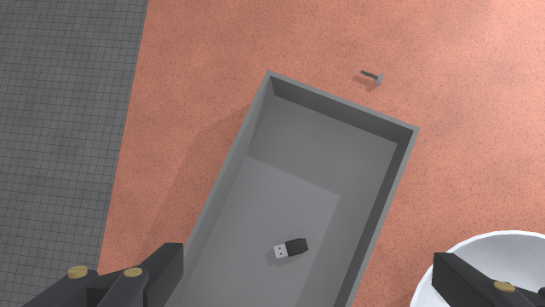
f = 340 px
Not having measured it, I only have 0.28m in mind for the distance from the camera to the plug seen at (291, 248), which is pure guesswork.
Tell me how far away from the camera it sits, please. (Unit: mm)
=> 331
